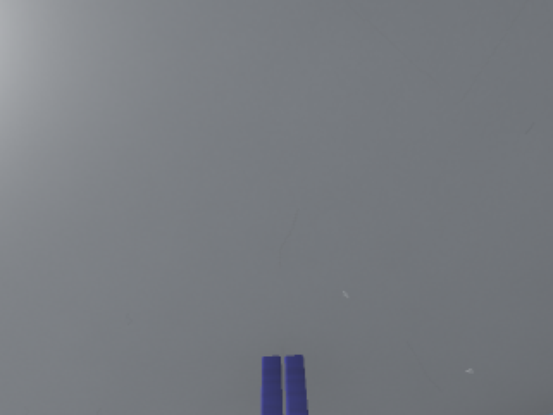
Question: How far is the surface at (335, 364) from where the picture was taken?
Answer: 11.3 cm

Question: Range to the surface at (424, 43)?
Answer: 8.8 cm

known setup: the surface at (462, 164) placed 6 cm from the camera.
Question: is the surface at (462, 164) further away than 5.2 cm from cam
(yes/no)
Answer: yes

